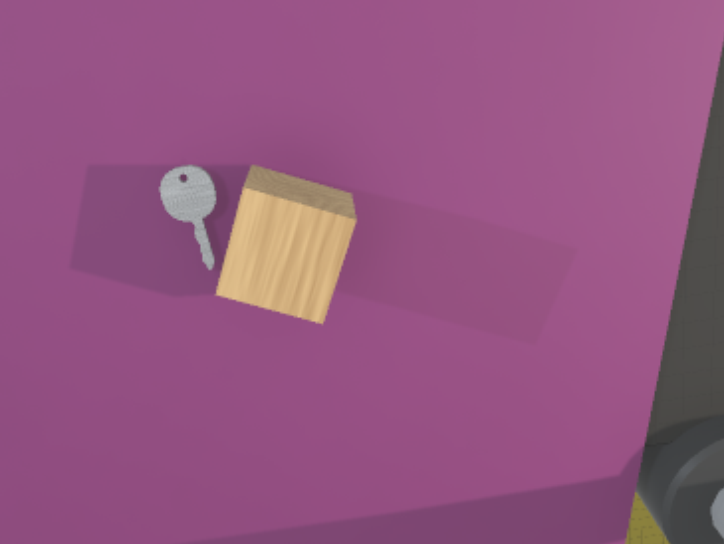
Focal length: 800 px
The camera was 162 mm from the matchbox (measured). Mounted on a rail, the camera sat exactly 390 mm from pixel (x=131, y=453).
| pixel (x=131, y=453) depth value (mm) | 390 |
